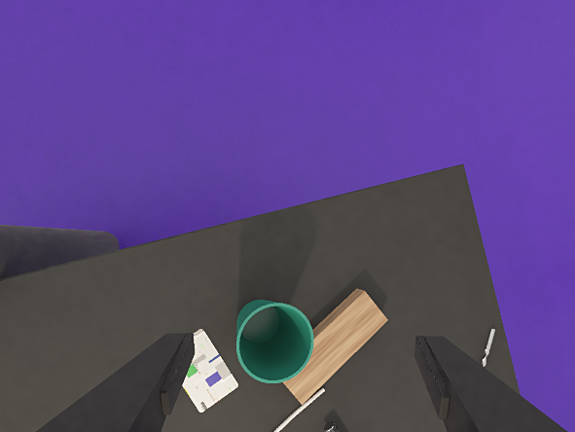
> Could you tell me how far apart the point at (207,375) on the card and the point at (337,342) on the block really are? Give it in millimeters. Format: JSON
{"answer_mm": 163}
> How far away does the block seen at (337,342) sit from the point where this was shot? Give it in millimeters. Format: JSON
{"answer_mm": 506}
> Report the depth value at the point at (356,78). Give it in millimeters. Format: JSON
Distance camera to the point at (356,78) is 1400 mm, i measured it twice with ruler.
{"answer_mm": 1400}
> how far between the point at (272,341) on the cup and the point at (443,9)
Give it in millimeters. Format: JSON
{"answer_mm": 1478}
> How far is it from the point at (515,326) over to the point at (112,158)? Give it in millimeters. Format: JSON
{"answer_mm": 1513}
